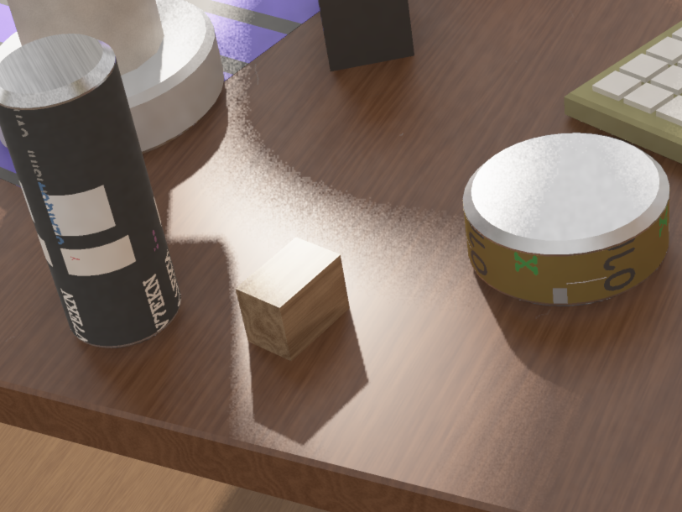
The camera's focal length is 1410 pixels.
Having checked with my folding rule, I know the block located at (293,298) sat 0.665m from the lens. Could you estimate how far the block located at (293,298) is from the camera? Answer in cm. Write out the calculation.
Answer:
Depth: about 66.5 cm, as given
Answer: 66.5 cm
